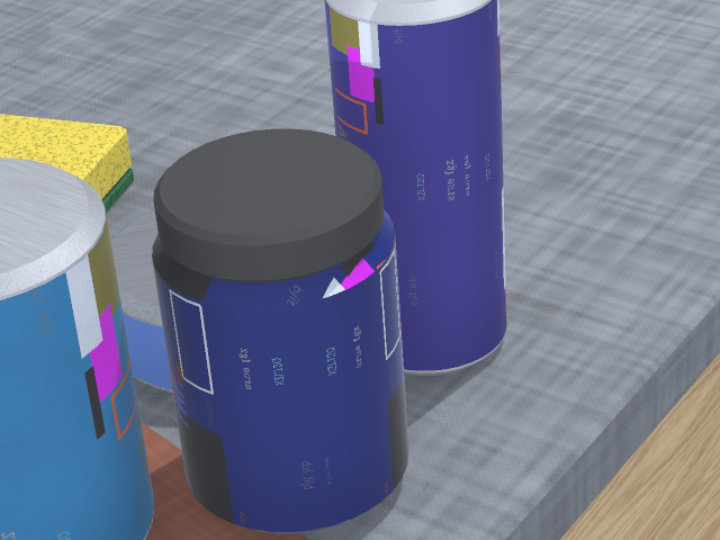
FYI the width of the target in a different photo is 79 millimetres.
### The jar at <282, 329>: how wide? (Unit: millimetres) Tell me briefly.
The width across the jar at <282, 329> works out to 67 millimetres.

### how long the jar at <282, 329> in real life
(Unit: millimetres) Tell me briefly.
The longest visible dimension of the jar at <282, 329> is 118 millimetres.

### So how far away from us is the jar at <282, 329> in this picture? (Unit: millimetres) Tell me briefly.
The distance between the lens and the jar at <282, 329> is 459 millimetres.

